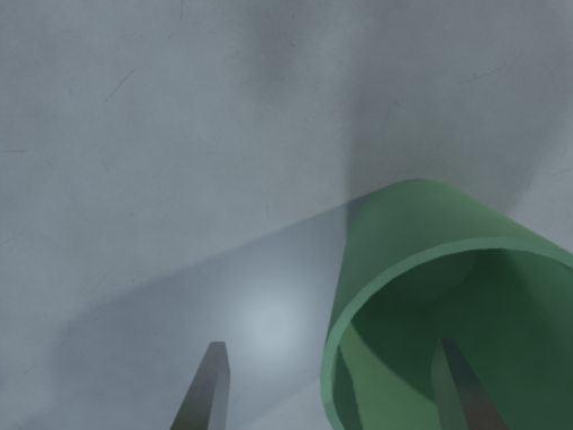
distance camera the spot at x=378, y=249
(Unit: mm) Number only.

143

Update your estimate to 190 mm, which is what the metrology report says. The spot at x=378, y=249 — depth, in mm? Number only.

190

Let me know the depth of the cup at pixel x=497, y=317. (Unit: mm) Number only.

253

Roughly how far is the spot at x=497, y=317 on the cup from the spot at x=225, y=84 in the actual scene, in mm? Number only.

182

